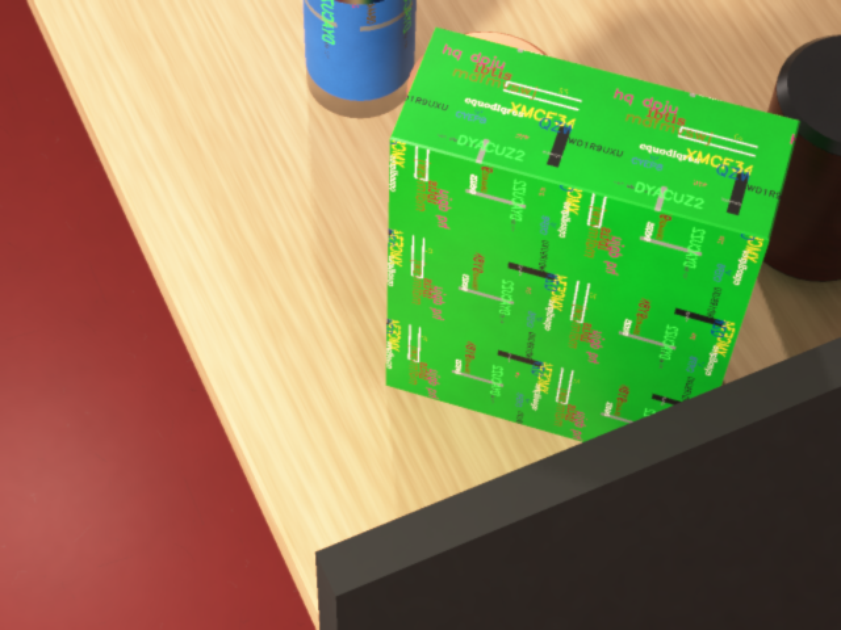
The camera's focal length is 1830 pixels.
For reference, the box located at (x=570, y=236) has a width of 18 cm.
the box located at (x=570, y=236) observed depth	87.7 cm.
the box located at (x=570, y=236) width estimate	18 cm.
